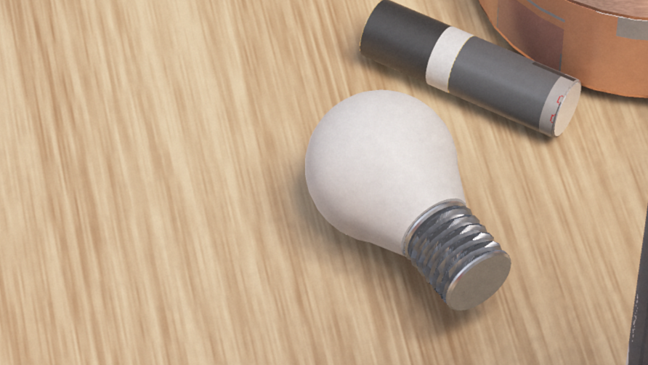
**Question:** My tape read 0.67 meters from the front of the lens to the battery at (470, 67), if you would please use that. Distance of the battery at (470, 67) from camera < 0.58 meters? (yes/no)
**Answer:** no

